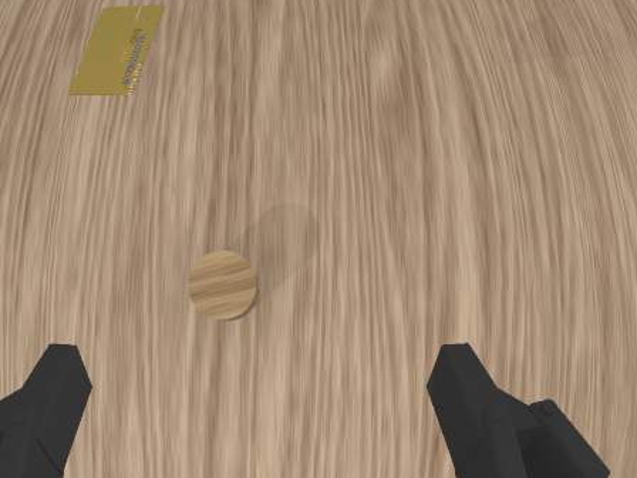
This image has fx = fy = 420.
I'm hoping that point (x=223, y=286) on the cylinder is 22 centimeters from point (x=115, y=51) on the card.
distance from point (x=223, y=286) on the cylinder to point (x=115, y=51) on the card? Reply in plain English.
approx 19.8 centimeters
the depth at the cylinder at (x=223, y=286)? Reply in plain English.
Its depth is about 21.1 centimeters.
